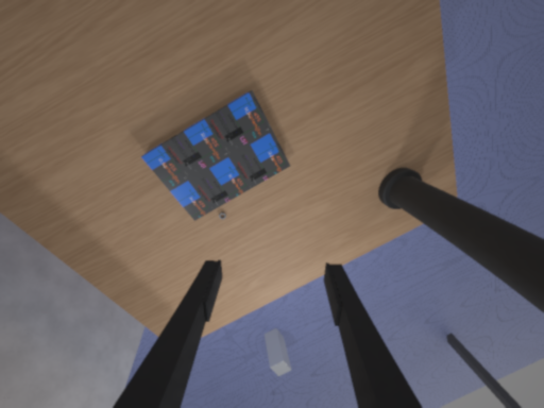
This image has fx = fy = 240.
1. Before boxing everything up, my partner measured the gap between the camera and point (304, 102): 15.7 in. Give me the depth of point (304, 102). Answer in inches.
15.7
